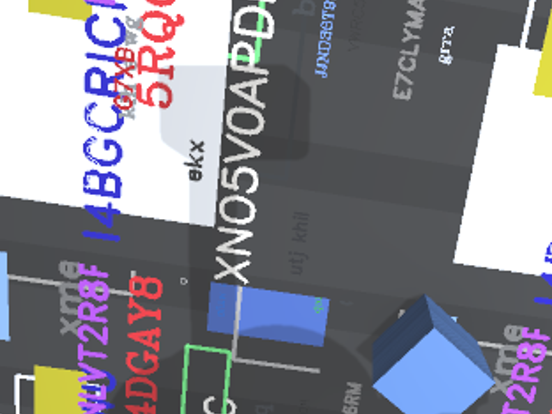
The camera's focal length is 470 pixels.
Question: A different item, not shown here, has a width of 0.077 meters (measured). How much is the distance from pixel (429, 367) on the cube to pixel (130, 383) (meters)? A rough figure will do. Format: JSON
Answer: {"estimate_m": 0.12}

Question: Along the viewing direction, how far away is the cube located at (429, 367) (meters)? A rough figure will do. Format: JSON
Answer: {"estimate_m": 0.14}

